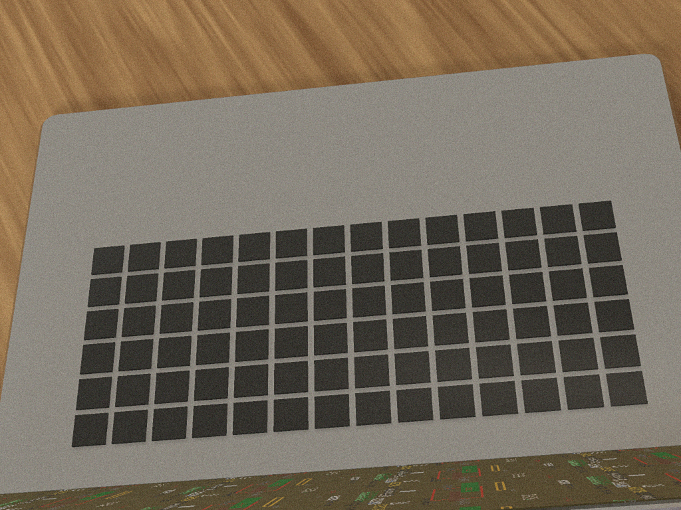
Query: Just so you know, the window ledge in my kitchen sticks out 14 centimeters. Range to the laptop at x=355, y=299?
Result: 57.5 centimeters
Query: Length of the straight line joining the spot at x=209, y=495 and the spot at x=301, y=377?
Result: 12.2 centimeters
